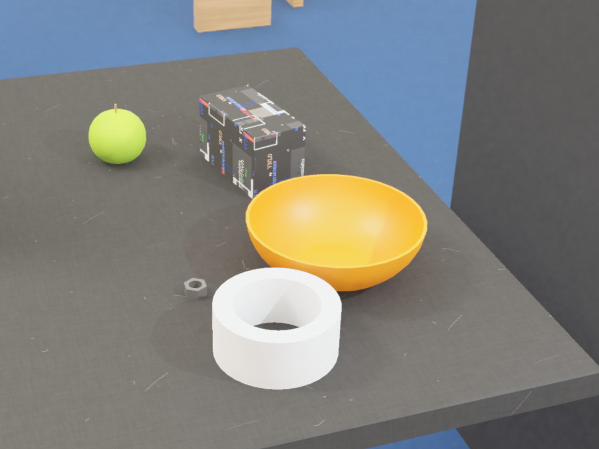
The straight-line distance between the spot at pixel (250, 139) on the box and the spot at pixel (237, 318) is 28.6 centimetres.
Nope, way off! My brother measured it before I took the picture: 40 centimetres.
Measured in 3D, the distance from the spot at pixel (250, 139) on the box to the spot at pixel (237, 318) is 40 centimetres.
